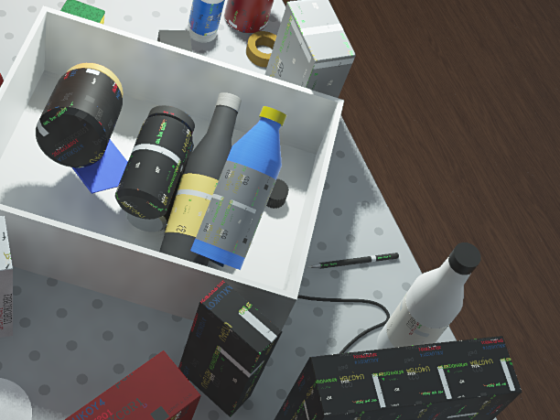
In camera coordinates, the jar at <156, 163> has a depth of 1.171 metres.
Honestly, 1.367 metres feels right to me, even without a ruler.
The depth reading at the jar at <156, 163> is 1.171 metres.
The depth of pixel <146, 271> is 1.138 metres.
